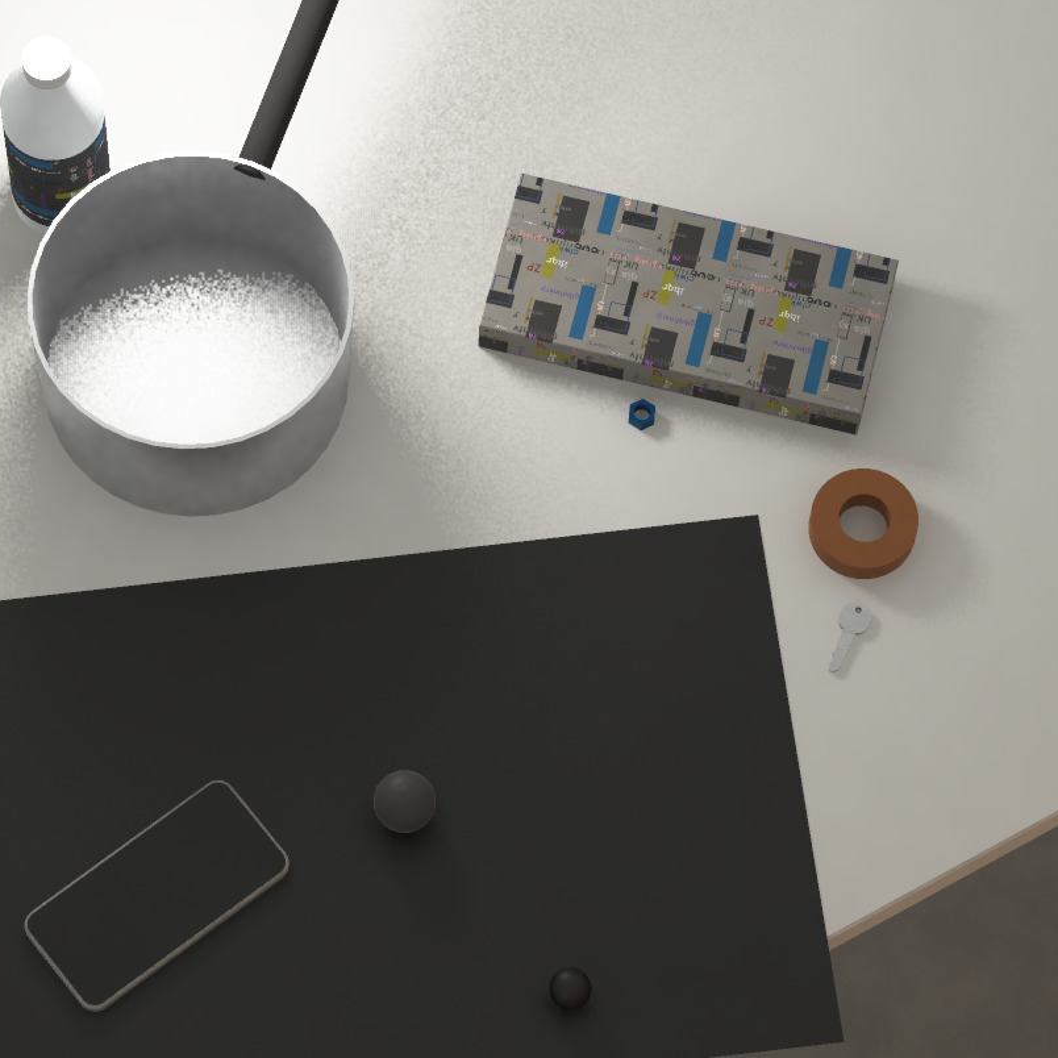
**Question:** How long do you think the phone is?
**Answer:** 0.15 m.

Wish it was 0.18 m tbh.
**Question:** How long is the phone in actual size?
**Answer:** 0.15 m.

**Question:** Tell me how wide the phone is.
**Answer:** 0.07 m.

